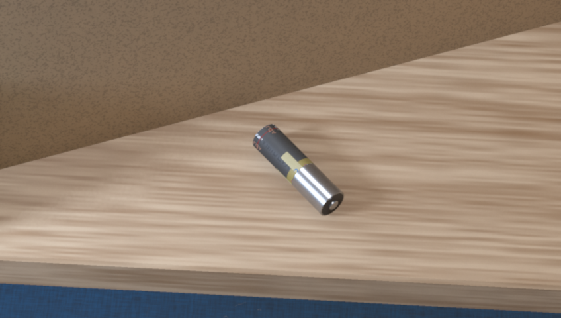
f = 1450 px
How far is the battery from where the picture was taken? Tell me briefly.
The camera sees the battery at a depth of 0.857 metres.
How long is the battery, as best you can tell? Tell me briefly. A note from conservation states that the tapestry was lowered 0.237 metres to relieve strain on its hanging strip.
The overall length of the battery works out to 0.068 metres.
